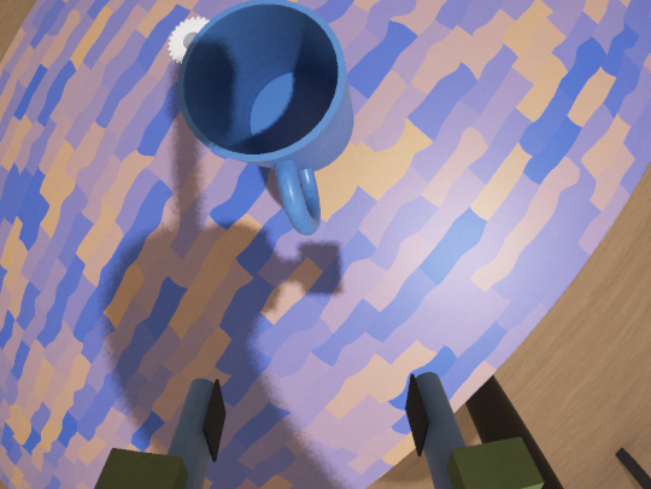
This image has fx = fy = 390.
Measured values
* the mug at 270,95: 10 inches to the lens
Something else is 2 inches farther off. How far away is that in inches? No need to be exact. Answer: 12
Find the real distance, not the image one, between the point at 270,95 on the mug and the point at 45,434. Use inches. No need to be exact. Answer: 17
